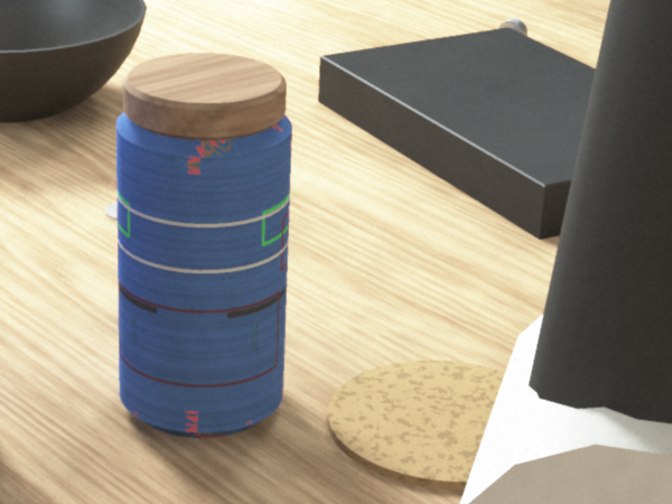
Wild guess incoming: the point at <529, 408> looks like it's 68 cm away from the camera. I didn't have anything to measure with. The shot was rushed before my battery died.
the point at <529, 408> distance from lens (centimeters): 43
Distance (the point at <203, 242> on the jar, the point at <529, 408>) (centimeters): 28
